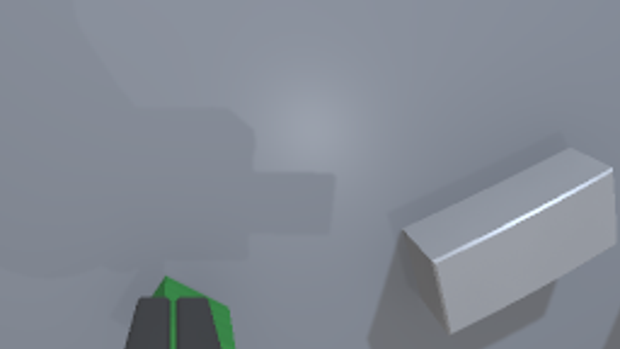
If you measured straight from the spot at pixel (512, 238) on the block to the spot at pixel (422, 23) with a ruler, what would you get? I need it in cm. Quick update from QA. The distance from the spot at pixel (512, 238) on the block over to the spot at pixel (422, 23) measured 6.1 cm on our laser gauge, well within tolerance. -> 6.1 cm
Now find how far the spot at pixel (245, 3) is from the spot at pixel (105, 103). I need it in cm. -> roughly 4.3 cm
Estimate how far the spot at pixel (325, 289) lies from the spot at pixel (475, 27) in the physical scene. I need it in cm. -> roughly 8.6 cm
